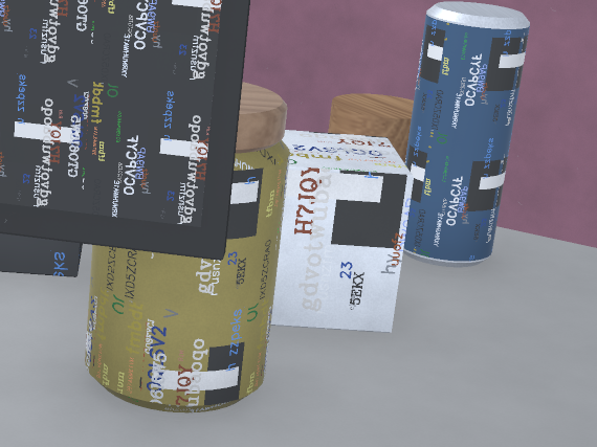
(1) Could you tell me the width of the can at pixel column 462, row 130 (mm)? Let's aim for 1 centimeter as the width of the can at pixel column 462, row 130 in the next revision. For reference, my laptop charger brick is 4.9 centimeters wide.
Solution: Around 52 mm.
